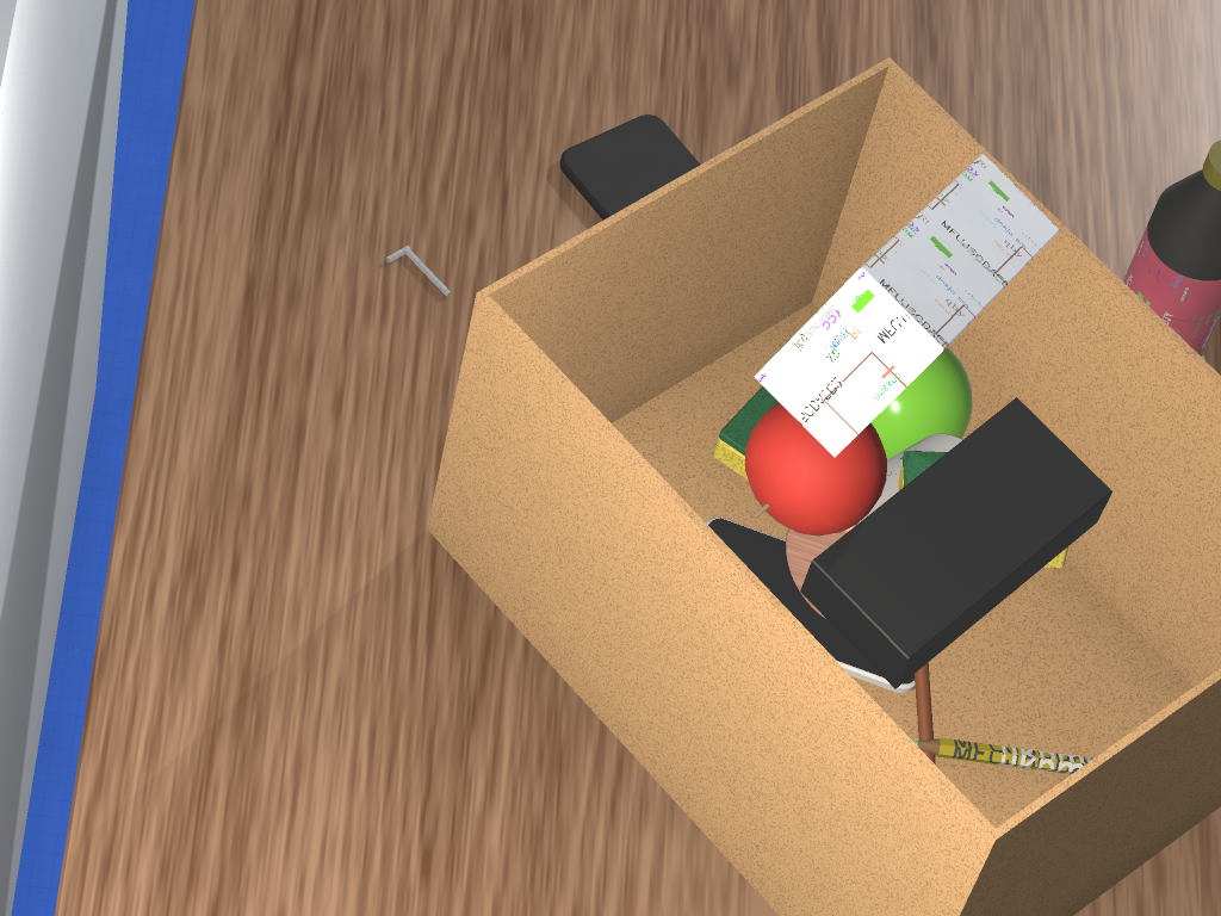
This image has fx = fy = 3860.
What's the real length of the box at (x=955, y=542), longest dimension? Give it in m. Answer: 0.16 m.
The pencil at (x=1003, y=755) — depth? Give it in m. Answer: 2.14 m.
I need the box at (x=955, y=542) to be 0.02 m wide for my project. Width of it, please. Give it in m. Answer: 0.08 m.
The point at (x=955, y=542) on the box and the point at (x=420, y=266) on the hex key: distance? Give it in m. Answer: 0.45 m.
